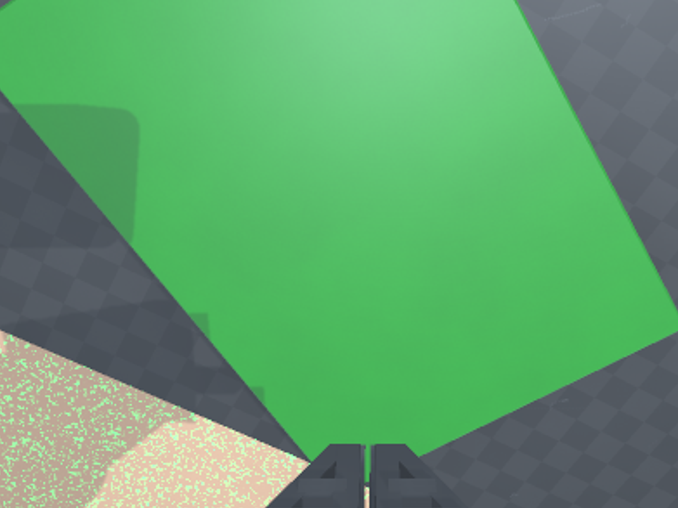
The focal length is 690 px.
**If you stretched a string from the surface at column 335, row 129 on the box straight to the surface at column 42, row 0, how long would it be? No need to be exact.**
The direct distance between the surface at column 335, row 129 on the box and the surface at column 42, row 0 works out to 9cm.

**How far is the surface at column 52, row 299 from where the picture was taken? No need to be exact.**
Along the camera's viewing axis, the surface at column 52, row 299 is 27cm out.

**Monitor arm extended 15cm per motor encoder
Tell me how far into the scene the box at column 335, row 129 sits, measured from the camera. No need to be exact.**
Measured from the camera, the box at column 335, row 129 is 20cm away.

